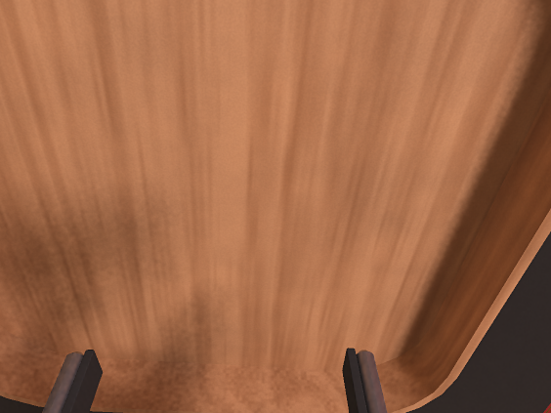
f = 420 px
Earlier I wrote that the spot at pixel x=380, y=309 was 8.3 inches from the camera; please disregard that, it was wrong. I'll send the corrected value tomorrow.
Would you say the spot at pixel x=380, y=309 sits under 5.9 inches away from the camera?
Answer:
no
